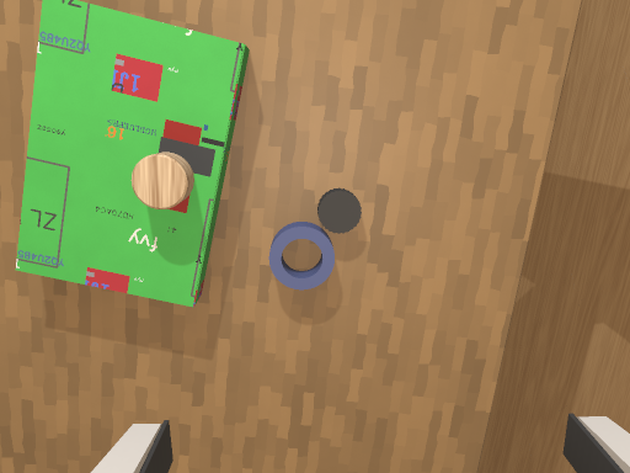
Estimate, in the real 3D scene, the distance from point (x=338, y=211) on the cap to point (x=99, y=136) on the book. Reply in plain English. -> Around 17.9cm, point to point.
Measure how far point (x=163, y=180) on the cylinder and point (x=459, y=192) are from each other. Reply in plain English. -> Around 22.5cm, point to point.
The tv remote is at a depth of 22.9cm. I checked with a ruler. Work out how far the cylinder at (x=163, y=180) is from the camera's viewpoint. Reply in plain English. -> It's roughly 31.3cm from the lens.
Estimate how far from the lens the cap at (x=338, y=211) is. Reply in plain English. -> About 36.1cm from the camera.
